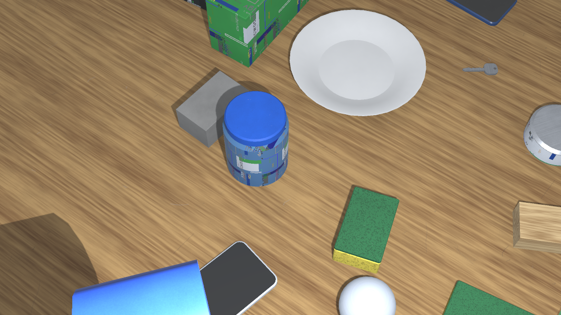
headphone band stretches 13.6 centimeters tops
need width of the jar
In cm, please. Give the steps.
Distance: about 82.3 cm
Edges: (224, 138), (288, 138)
Size in pixels = 288 - 224 = 64 px
Focal length: about 670 px
True size = distance * size in pixels / focal length = 82.3 * 64 / 670 = 7.9 cm
